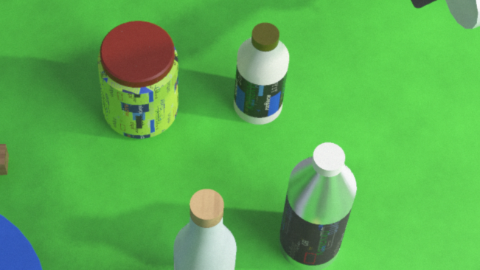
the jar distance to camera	116.2 cm
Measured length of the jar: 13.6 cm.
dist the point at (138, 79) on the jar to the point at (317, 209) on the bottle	23.4 cm
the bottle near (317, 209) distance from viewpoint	101.9 cm
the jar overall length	13.6 cm
